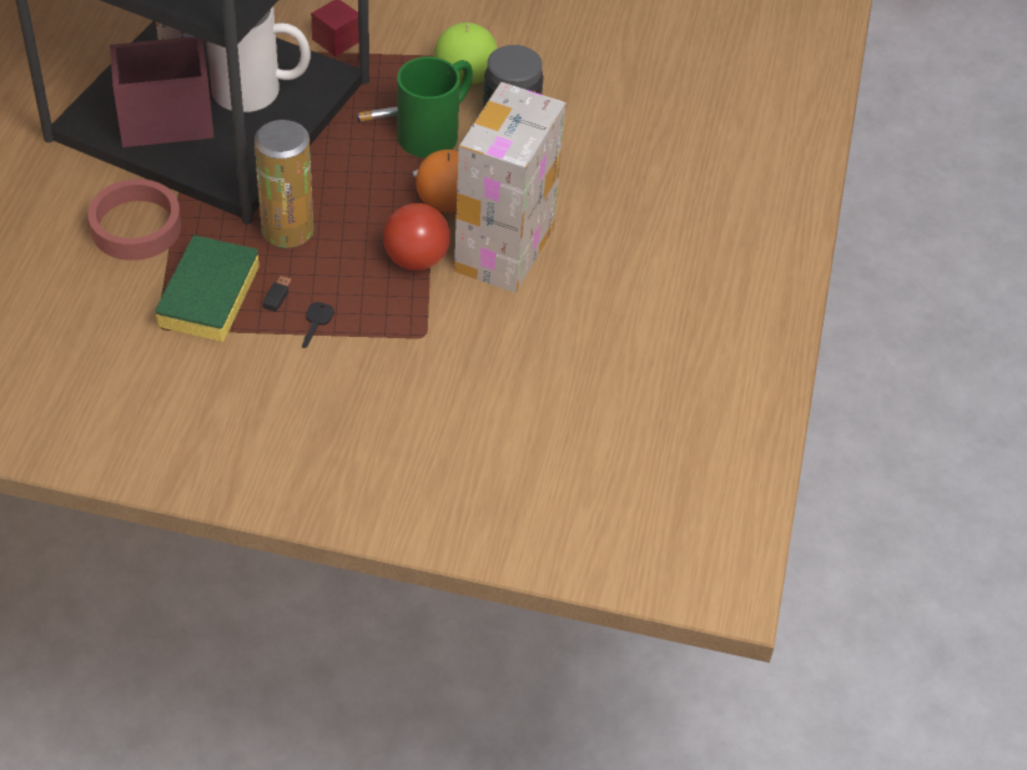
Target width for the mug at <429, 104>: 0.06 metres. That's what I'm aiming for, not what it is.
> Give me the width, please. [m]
0.07
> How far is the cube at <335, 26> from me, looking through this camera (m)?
2.01
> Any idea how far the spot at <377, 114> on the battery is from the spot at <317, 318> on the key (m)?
0.29
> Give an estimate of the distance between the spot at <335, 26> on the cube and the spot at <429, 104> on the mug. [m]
0.2
